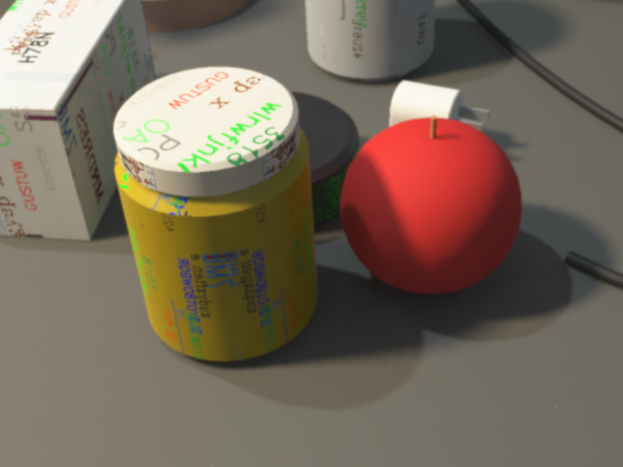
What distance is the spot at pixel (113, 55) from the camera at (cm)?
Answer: 47.8
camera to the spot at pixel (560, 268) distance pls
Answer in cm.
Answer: 42.9
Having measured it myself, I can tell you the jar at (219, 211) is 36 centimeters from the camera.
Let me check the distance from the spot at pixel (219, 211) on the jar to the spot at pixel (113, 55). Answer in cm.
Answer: 19.1
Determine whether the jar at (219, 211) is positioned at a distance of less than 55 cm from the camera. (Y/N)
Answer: Y
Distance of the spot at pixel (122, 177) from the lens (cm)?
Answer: 37.8
